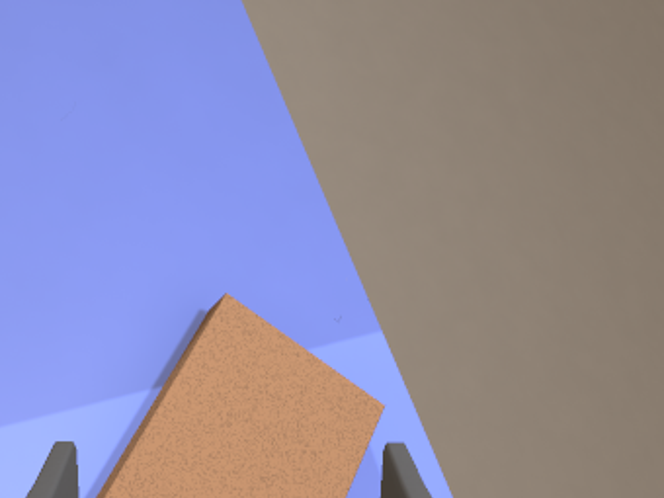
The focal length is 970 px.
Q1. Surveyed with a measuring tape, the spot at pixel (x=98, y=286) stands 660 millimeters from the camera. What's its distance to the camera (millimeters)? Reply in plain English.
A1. I'll go with the given 660 millimeters.

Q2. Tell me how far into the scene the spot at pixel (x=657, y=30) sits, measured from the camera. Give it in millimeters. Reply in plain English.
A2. The depth is 3192 millimeters.

